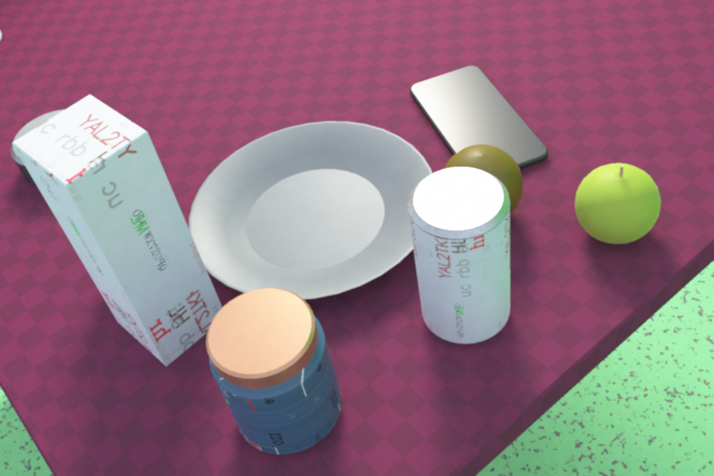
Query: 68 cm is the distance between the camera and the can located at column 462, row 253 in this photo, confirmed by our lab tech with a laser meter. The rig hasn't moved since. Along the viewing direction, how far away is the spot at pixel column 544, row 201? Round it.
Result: 90 cm
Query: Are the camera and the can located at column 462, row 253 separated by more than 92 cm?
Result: No
